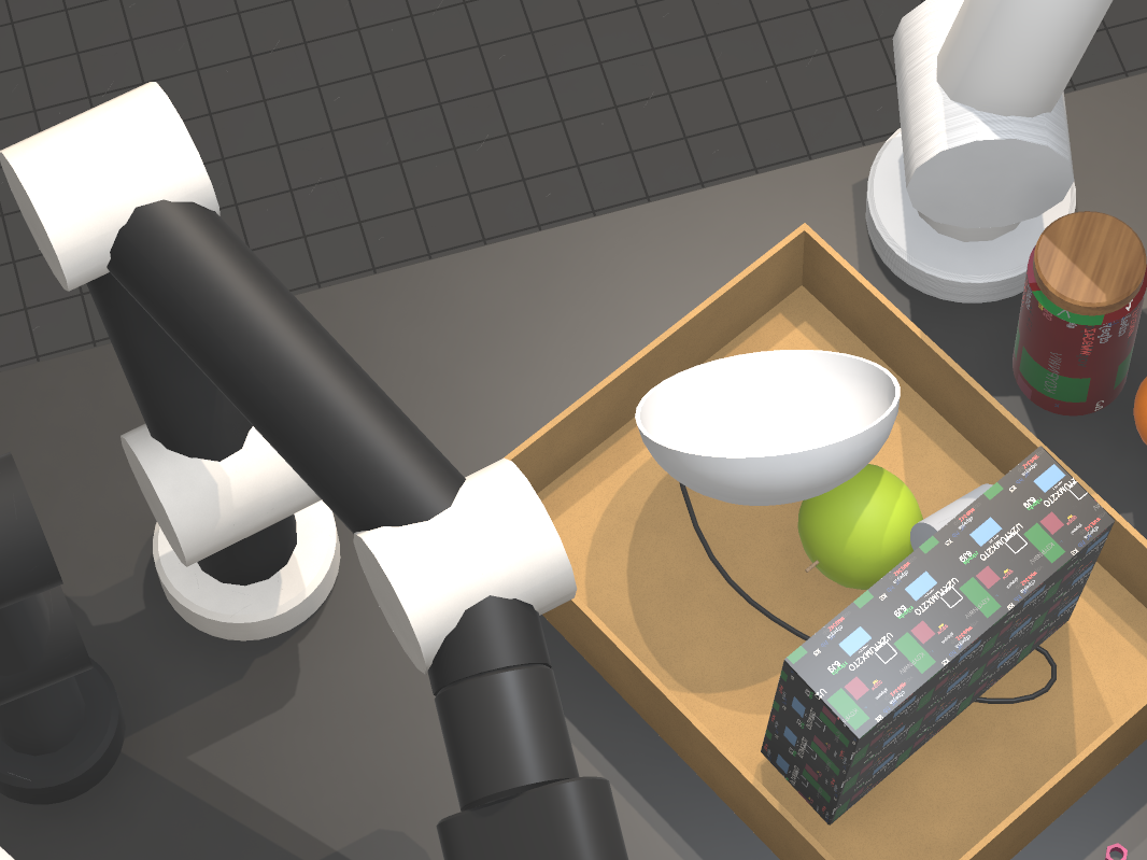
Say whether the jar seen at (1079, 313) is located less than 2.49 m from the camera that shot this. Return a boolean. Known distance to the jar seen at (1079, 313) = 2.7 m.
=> false
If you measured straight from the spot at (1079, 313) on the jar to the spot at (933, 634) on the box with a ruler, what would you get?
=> ~0.33 m
